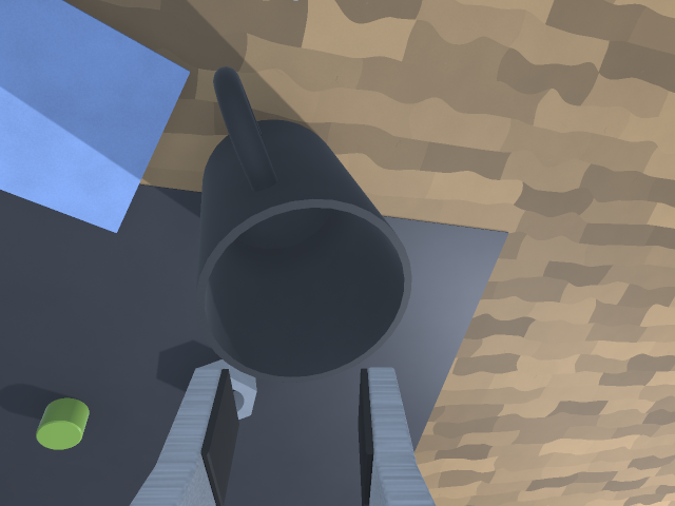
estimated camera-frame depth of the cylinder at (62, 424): 28cm
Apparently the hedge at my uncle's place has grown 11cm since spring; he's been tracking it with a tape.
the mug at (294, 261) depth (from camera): 26cm
